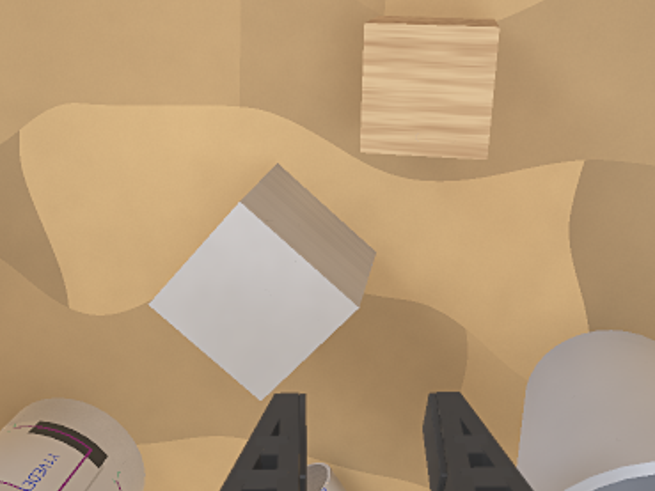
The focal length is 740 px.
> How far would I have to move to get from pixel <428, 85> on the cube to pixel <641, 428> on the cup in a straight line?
3.6 in
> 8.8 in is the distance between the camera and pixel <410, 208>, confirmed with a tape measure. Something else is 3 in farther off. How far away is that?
11.8 in
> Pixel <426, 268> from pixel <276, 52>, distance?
3.1 in
